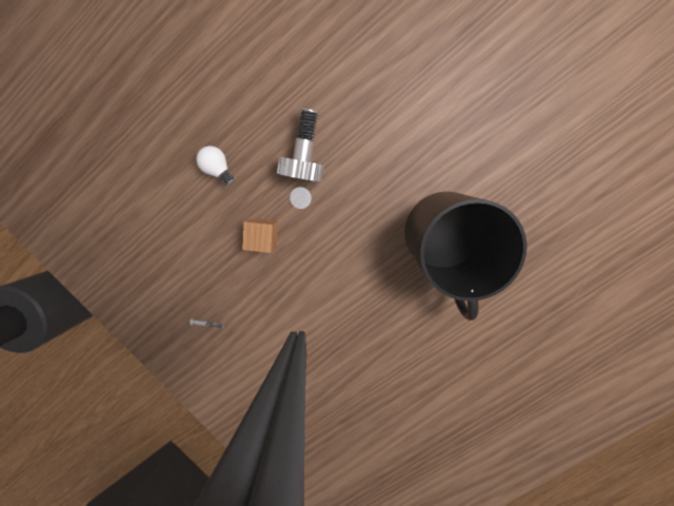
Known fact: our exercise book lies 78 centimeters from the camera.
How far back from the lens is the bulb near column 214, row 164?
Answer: 38.4 centimeters
